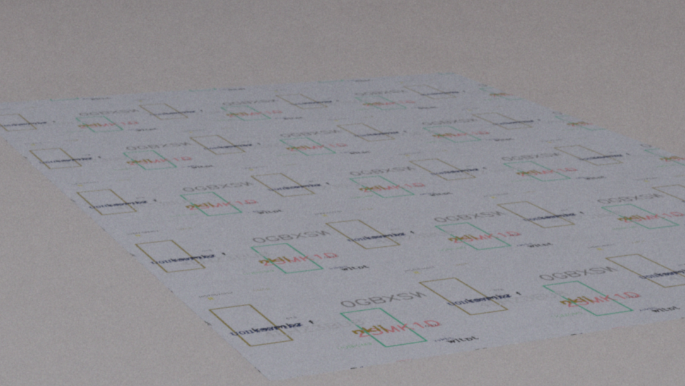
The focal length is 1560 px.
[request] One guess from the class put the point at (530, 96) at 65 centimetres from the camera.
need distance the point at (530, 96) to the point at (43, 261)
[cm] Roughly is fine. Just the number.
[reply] 28
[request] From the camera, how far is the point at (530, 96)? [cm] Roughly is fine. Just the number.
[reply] 63
